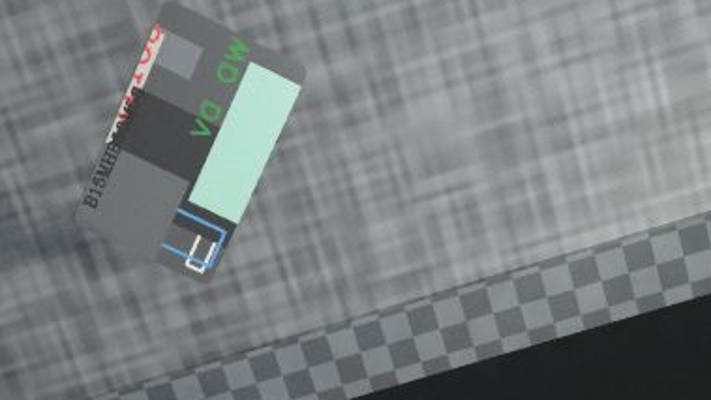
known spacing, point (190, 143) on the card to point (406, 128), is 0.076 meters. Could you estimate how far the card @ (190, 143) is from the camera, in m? 0.245
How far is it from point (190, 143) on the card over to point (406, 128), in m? 0.076
